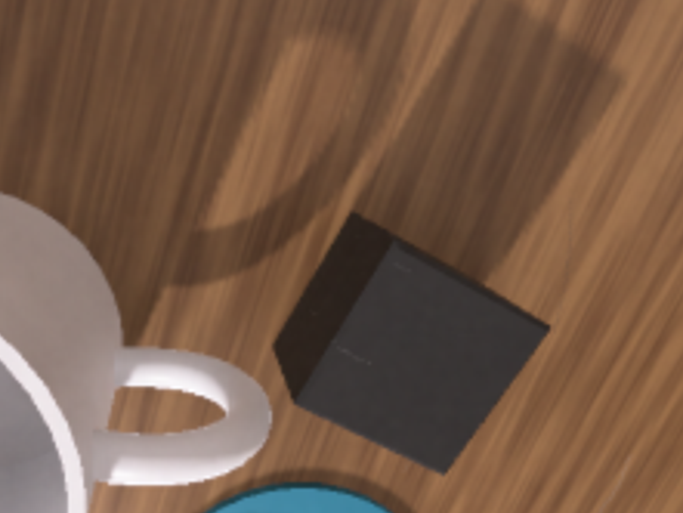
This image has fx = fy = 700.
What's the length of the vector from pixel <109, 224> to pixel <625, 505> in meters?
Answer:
0.186
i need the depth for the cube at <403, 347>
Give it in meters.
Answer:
0.159
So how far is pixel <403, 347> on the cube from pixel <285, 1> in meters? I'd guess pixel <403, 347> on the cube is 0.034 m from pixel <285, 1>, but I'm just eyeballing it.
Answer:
0.088
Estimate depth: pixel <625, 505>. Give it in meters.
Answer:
0.236
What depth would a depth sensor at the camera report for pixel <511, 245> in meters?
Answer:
0.207
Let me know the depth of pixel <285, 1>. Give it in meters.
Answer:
0.18
